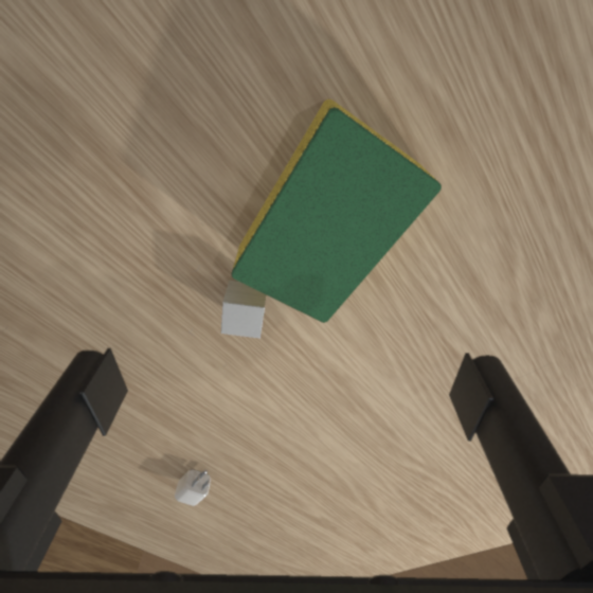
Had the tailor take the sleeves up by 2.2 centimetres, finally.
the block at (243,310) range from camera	25.7 centimetres
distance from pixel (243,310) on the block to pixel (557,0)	24.6 centimetres
